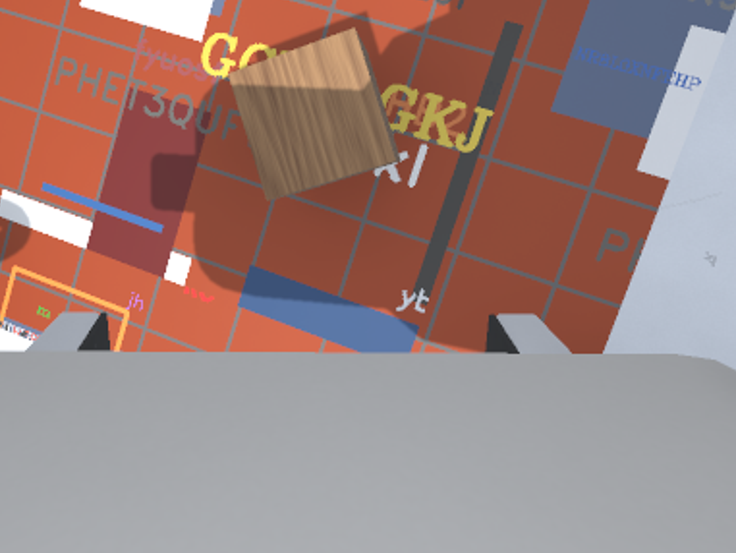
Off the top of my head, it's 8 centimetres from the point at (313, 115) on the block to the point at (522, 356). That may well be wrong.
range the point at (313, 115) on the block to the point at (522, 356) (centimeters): 11
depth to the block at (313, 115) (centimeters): 16
